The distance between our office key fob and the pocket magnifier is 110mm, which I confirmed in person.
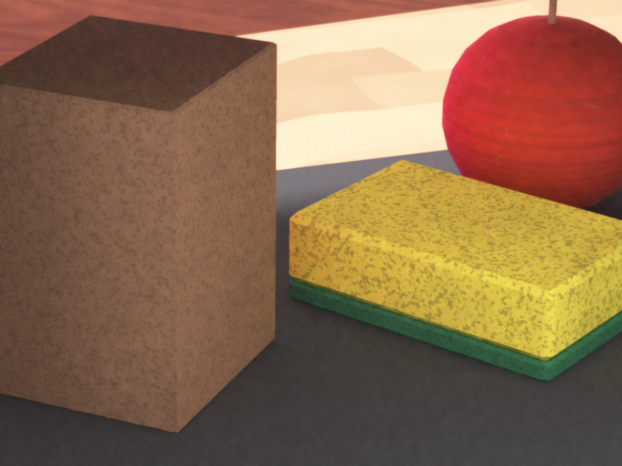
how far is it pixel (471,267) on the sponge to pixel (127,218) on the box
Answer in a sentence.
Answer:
My estimate is 106mm.
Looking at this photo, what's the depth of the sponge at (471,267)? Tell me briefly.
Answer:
Around 593mm.
